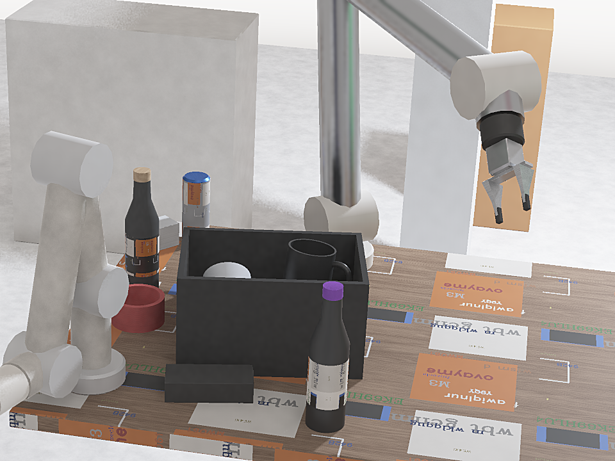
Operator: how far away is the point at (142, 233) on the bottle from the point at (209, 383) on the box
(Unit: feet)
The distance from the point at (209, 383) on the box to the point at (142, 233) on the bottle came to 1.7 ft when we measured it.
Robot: 1.7 ft
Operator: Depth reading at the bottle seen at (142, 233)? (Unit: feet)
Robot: 10.4 ft
